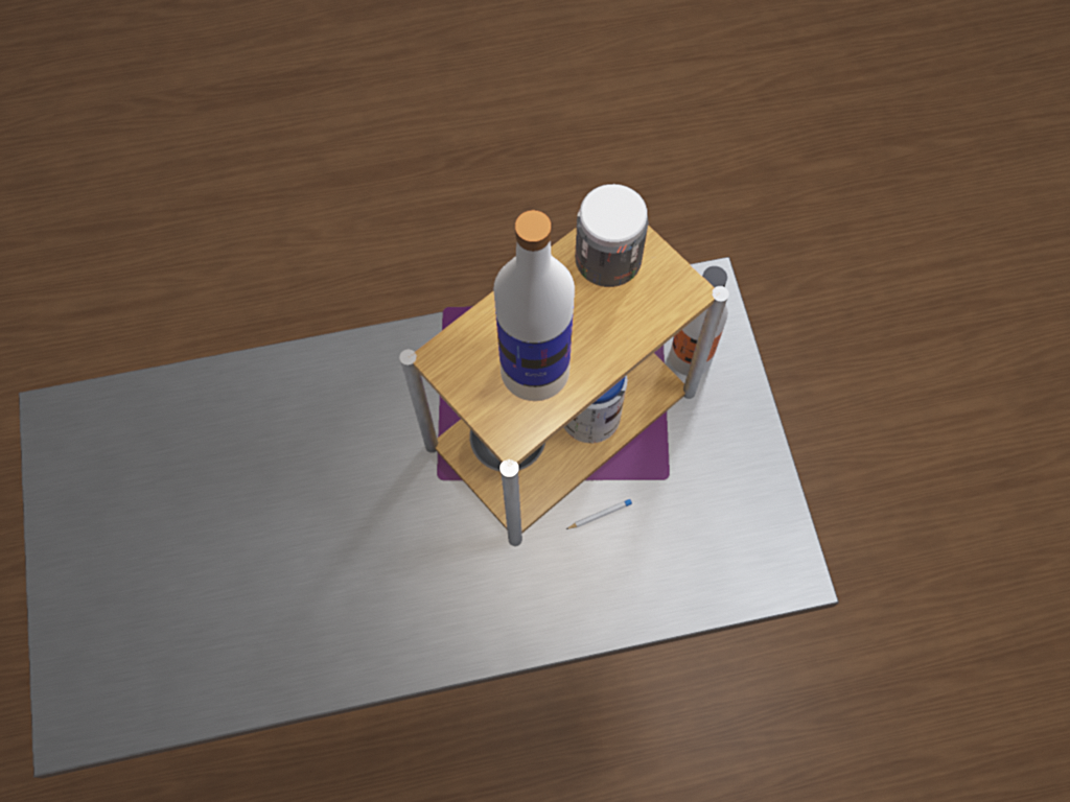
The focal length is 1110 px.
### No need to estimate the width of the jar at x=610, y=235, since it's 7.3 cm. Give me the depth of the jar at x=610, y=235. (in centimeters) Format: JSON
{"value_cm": 115.5}

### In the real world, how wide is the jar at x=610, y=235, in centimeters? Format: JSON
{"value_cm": 7.3}

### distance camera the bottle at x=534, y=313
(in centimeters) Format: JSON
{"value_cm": 101.4}

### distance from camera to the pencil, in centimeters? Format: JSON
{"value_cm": 144.1}

